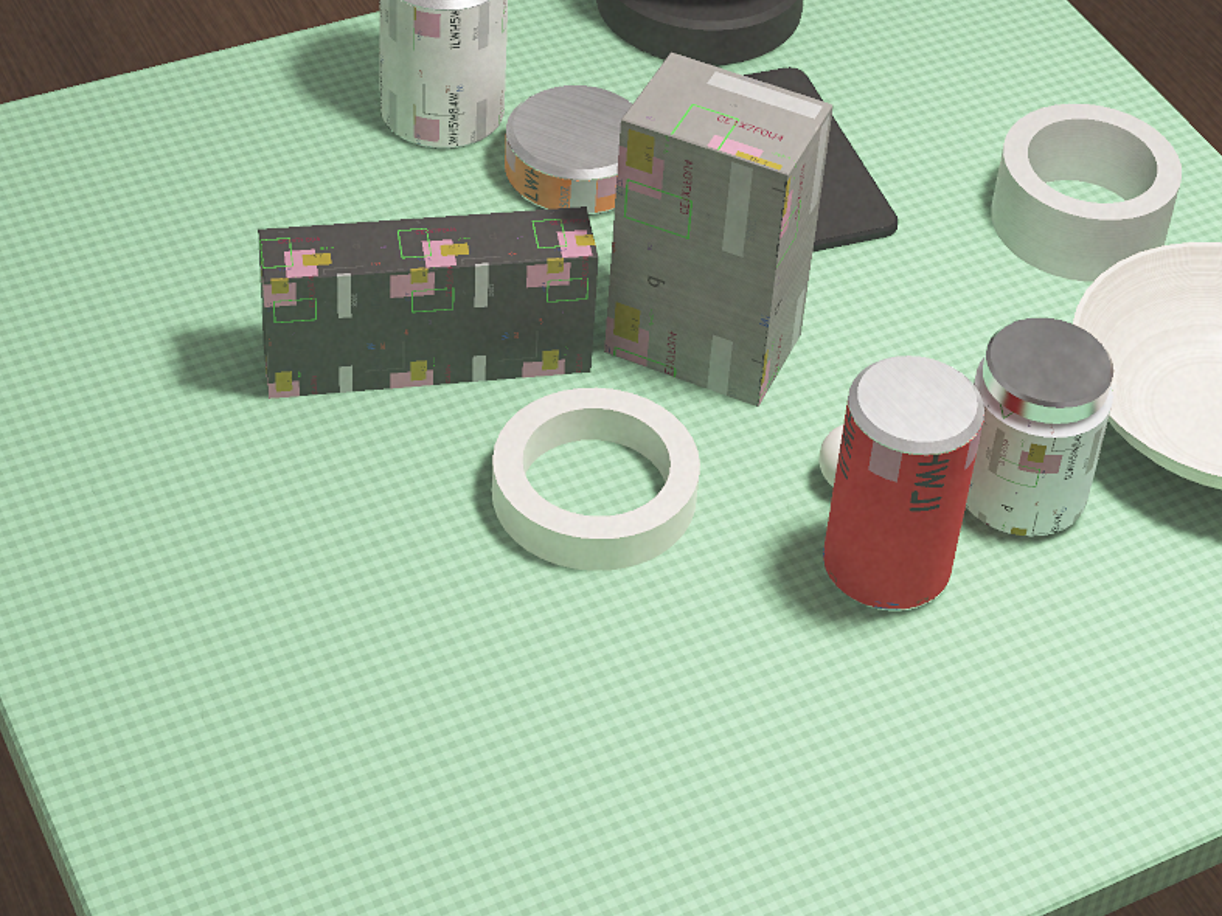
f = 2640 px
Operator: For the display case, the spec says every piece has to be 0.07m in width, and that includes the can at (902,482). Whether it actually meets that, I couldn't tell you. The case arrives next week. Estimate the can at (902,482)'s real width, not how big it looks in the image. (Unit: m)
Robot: Close to 0.06m.
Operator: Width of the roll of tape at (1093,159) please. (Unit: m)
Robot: Around 0.1m, I'd say.
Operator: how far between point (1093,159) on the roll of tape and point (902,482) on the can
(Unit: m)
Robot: They're about 0.38m apart.
